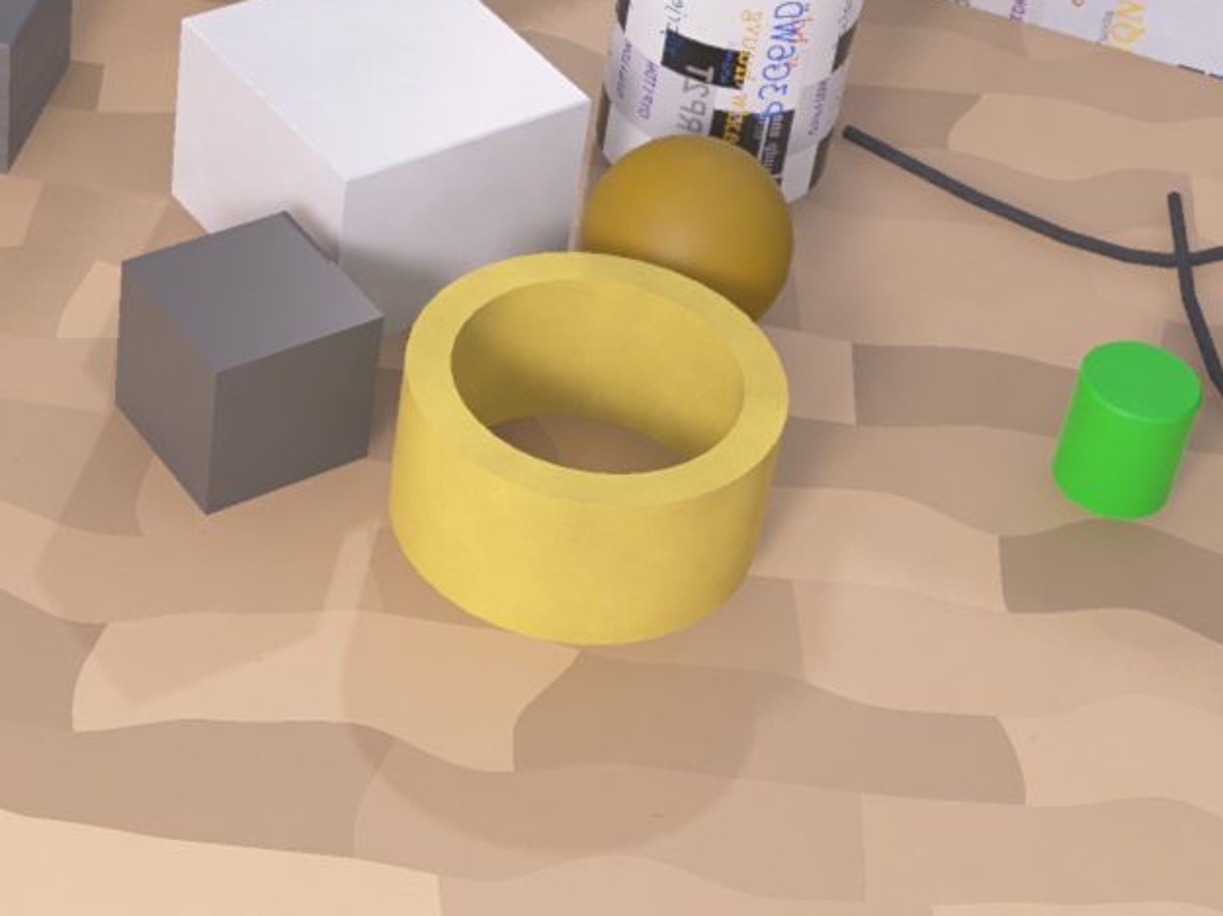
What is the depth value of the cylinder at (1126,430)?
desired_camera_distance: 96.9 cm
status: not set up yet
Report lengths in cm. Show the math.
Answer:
Actual span ~ 4.8 cm
Edge pixels: (1098, 512), (1153, 347)
Apparent span = sqrt((1153 - 1098)**2 + (512 - 347)**2) = 174 px
Focal length ~ 3040 px
Depth = focal length * actual span / apparent span = 3040 * 4.8 / 174 = 83.9 cm
